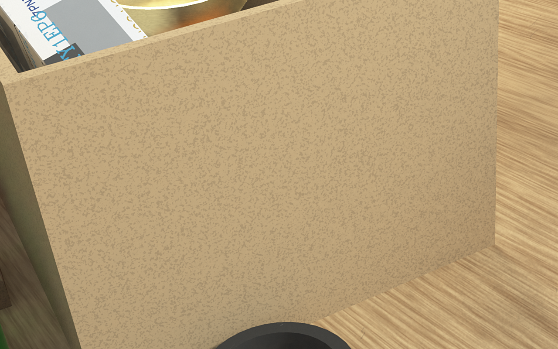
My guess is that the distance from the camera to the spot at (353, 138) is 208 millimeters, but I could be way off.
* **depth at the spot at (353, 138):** 530 millimeters.
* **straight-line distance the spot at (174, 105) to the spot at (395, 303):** 220 millimeters.
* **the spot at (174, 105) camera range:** 465 millimeters.
